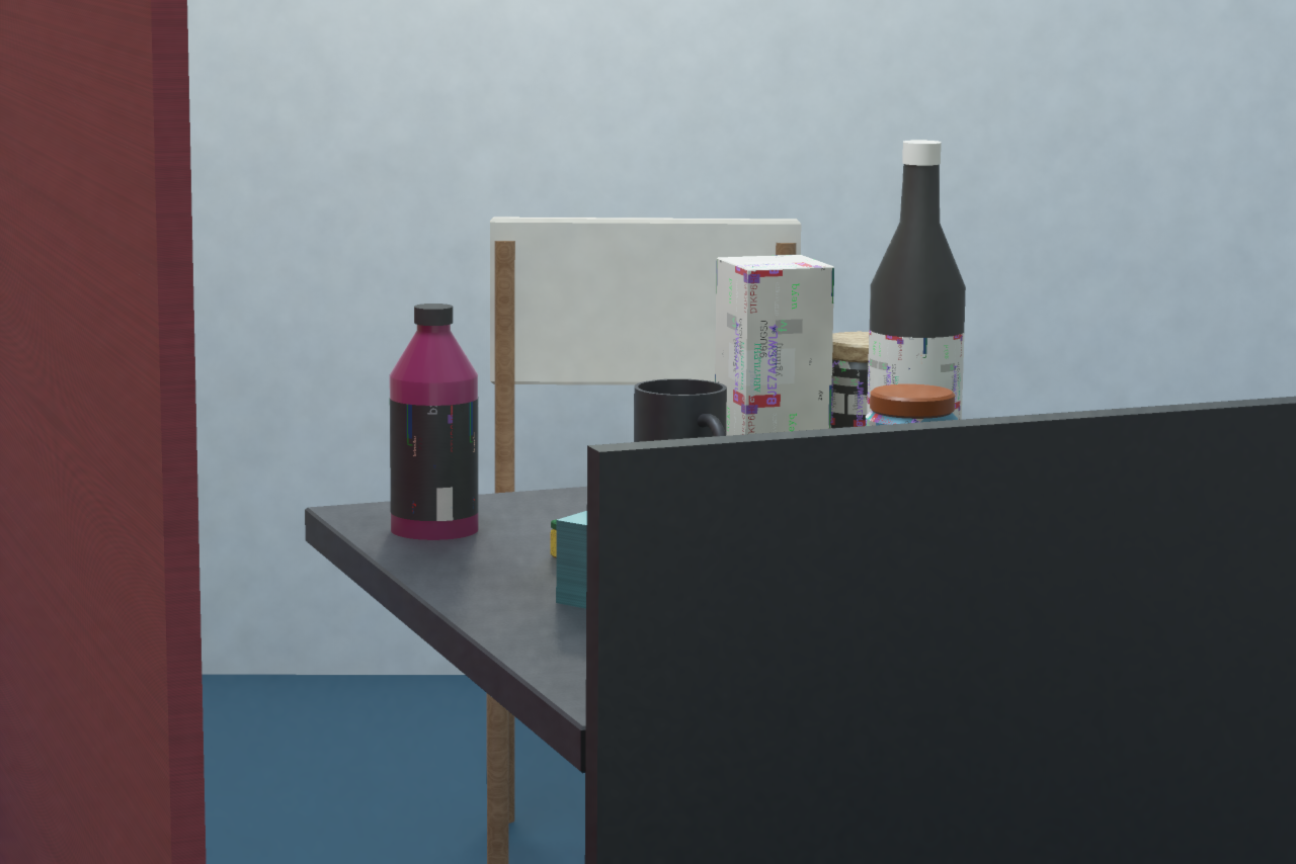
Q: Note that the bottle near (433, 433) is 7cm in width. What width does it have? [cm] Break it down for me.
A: Actual span ≈ 7.0 cm, as given
No estimate is needed, so the answer is 7.0 cm.
